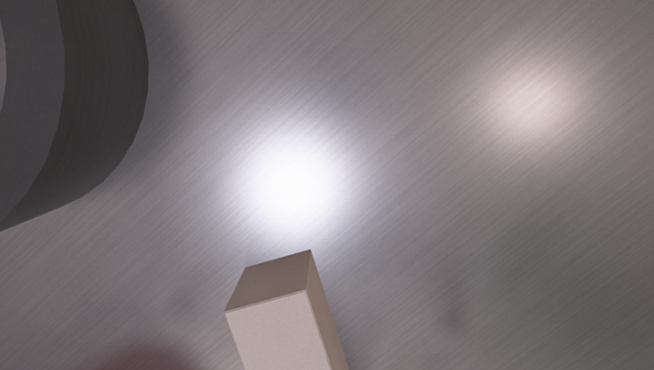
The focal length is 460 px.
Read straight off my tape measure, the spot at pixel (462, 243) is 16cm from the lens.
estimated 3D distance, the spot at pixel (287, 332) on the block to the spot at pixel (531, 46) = 11.6cm
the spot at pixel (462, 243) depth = 16cm
